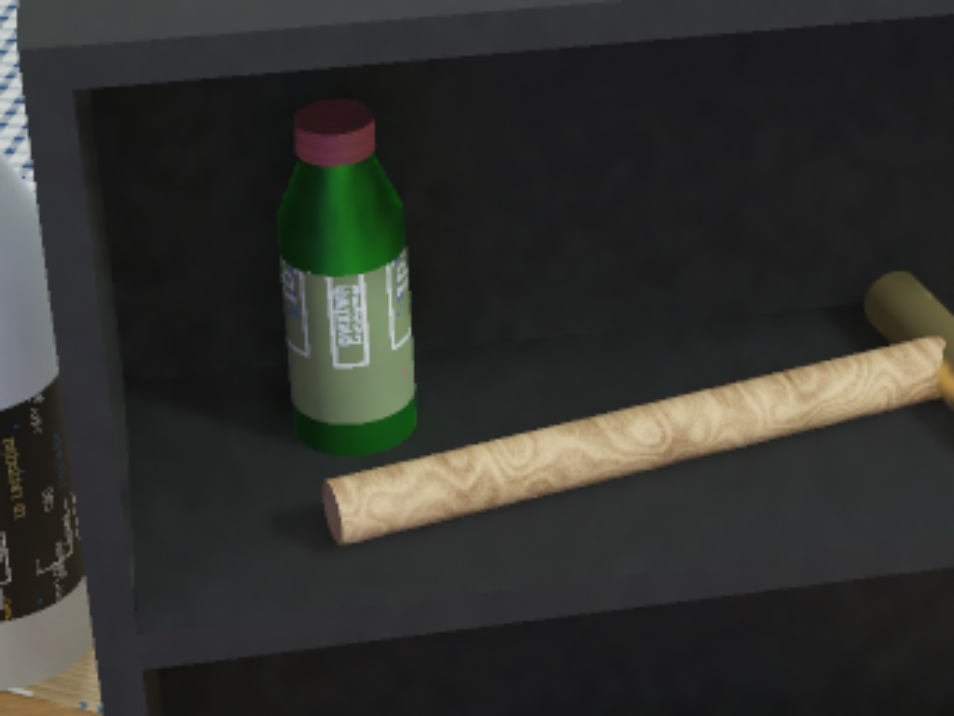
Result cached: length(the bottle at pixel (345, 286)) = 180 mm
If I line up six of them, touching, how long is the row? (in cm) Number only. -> 108
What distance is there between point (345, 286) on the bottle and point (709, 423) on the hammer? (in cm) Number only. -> 19
